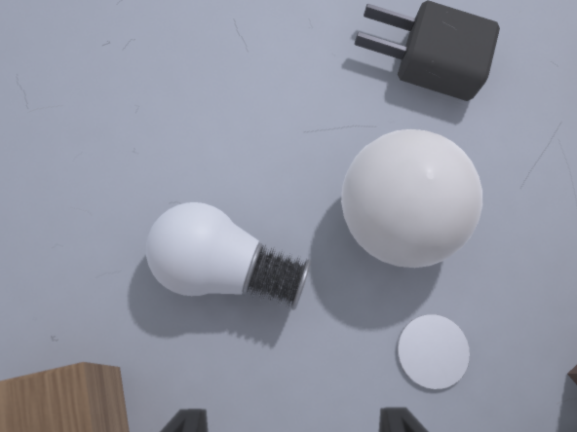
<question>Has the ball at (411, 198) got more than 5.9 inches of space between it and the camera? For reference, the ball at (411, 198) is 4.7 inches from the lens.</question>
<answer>Nope.</answer>
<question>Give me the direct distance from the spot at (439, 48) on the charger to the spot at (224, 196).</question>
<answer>2.6 inches.</answer>
